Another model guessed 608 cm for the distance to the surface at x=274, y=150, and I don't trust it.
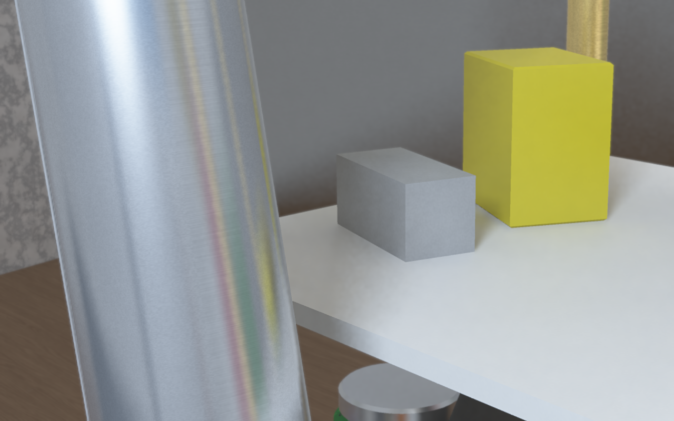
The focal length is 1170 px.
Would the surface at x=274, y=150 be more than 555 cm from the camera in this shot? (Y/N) N
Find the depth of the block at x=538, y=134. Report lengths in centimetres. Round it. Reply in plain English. Along the camera's viewing axis, the block at x=538, y=134 is 42 cm out.
